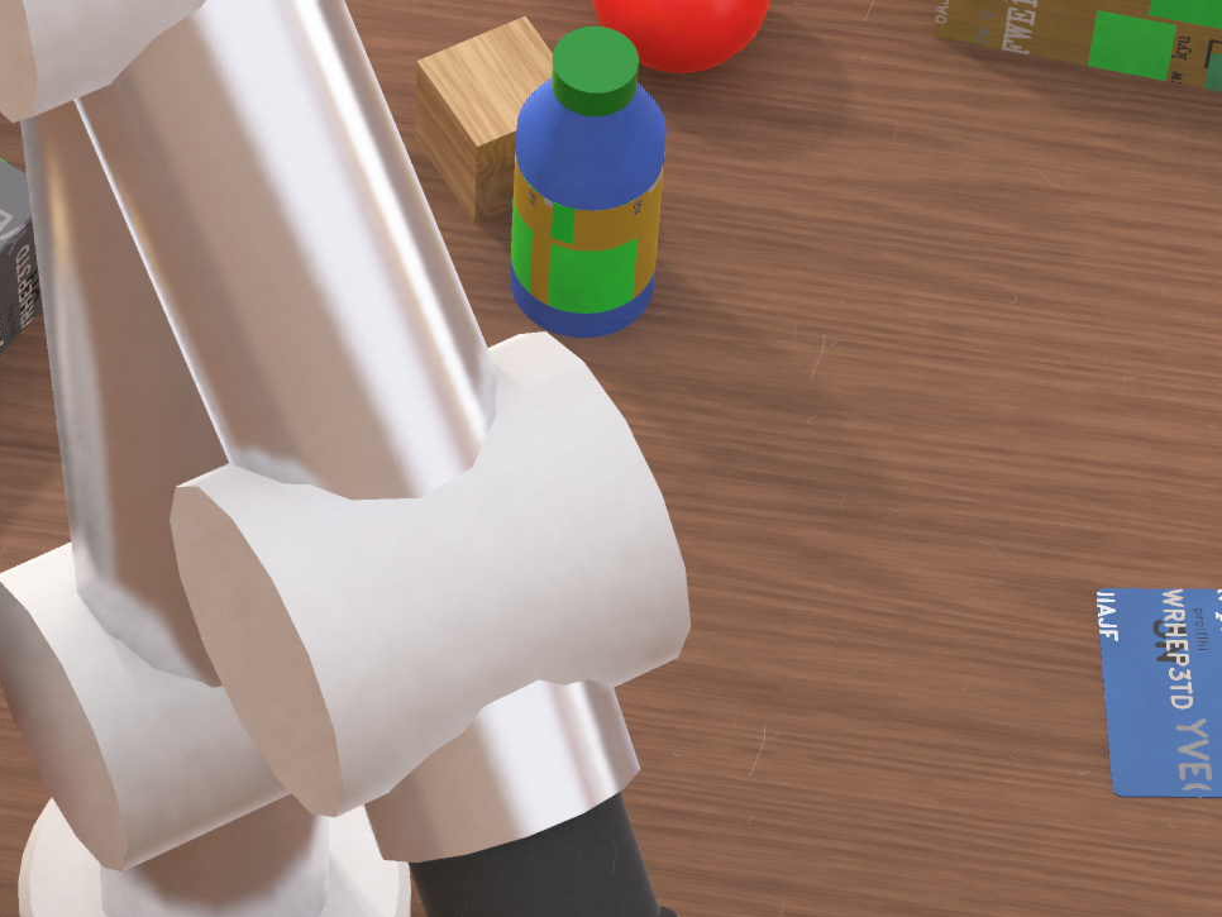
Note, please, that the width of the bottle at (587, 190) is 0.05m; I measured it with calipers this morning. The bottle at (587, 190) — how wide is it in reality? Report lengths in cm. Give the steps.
True size ≈ 5.0 cm (your figure)
There's nothing to calculate: the width is 5.0 cm.
